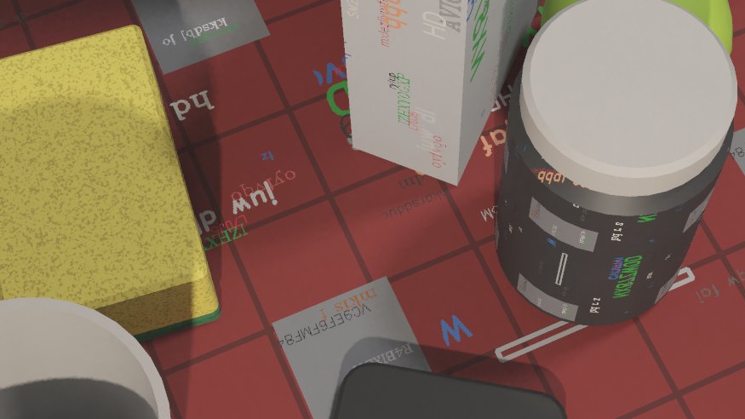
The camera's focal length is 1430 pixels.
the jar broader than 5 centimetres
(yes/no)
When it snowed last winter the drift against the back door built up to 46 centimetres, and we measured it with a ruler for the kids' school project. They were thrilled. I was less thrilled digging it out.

yes

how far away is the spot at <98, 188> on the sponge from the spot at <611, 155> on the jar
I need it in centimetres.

17

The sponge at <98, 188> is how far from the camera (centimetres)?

46

